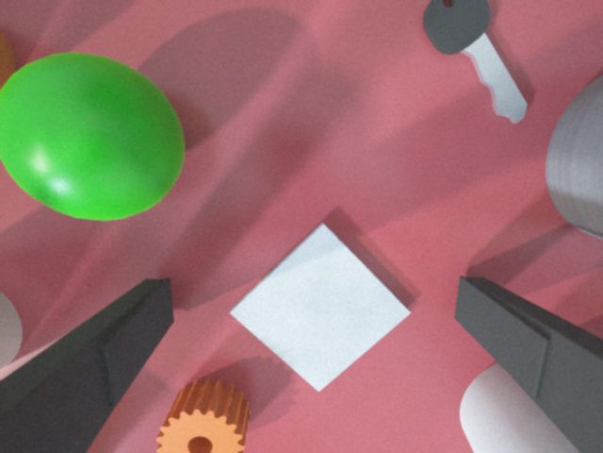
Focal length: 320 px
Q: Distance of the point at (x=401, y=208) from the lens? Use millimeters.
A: 115 millimeters.
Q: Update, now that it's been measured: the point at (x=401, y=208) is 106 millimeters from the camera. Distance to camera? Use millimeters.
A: 106 millimeters.
